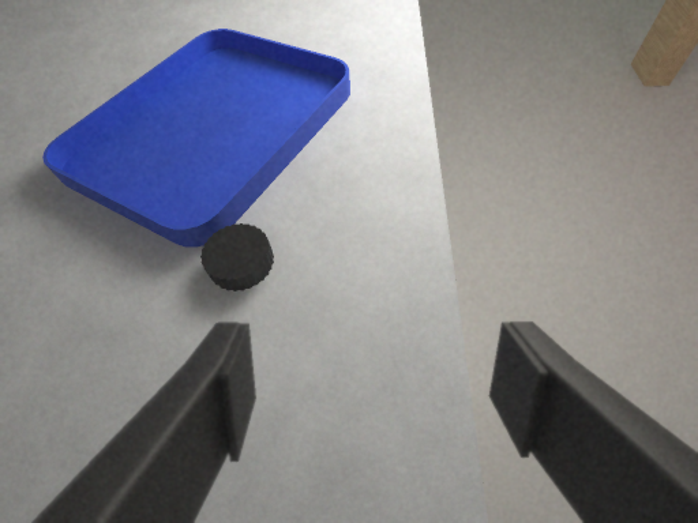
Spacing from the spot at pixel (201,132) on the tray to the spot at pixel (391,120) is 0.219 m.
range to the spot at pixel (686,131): 1.401 m.
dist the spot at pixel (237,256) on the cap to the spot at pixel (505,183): 1.186 m.
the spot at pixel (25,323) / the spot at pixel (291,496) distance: 0.269 m.
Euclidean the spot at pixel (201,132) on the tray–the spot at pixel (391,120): 0.219 m.
